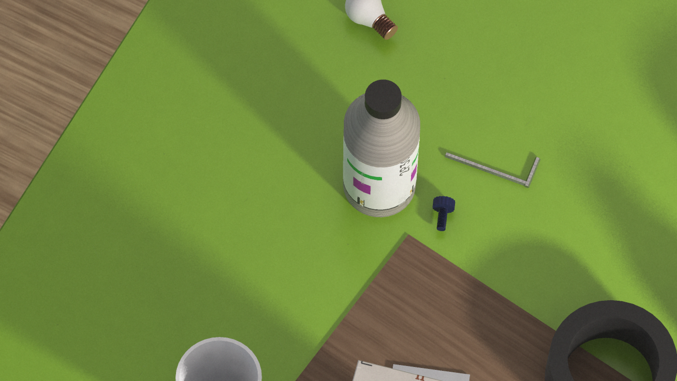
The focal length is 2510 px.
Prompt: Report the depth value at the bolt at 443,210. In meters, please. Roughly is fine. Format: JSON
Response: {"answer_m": 2.2}

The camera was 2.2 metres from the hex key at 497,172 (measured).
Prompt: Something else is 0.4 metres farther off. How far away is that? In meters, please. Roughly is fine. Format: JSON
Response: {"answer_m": 2.6}

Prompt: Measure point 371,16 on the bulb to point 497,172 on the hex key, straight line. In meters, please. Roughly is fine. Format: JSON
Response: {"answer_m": 0.2}

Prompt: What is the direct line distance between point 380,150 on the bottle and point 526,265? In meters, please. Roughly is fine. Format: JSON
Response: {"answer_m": 0.2}

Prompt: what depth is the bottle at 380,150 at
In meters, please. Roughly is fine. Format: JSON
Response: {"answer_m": 2.1}

